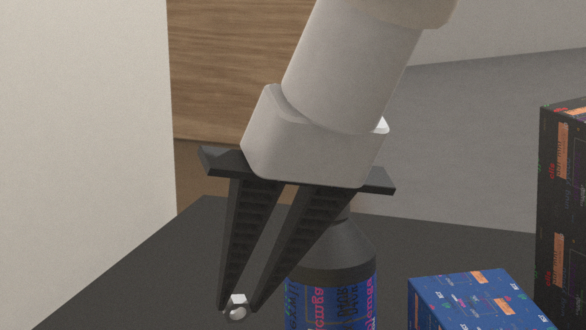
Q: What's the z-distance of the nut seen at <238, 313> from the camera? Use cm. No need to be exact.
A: 91
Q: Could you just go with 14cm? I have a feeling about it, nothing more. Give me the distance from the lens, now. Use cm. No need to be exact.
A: 91
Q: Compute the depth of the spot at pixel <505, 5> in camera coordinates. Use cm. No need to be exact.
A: 418
